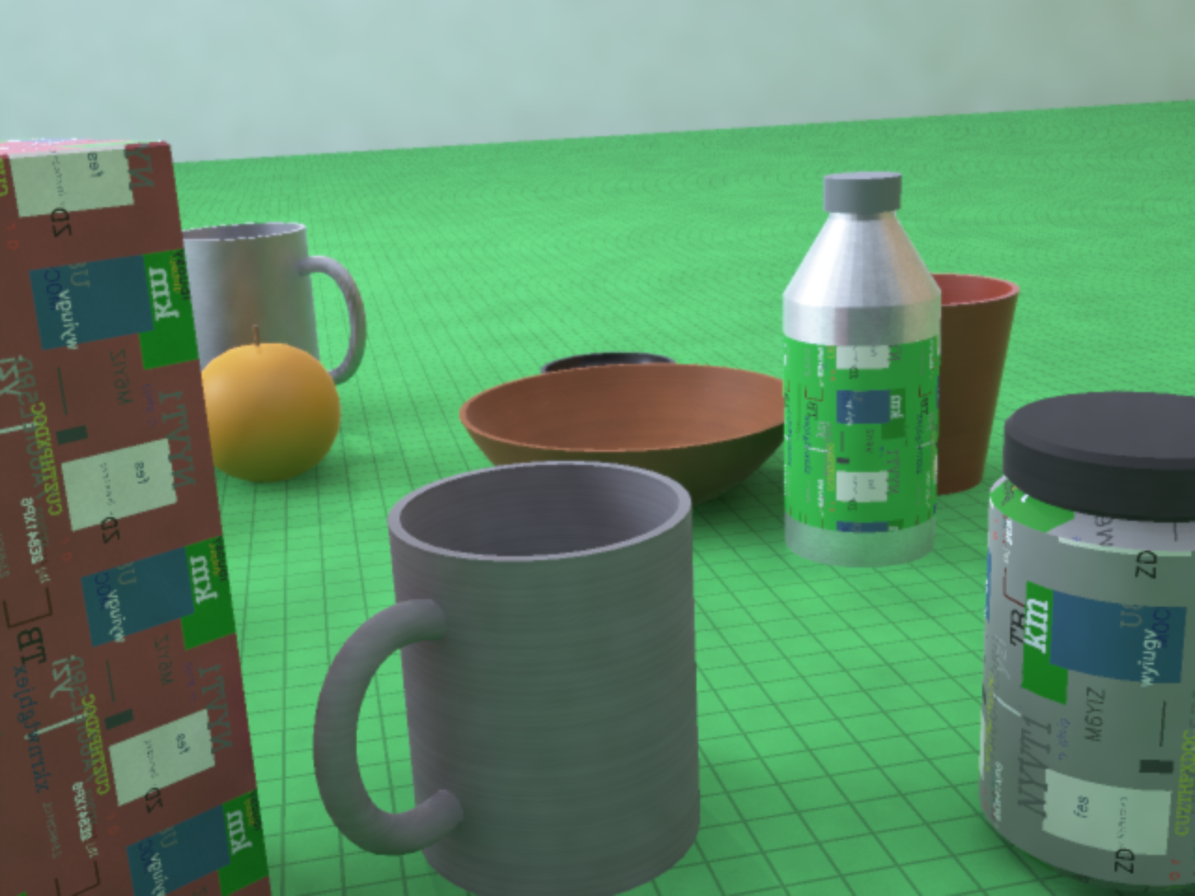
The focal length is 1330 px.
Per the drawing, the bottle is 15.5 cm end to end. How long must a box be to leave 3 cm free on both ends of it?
21.5 cm
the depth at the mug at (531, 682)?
roughly 31.4 cm
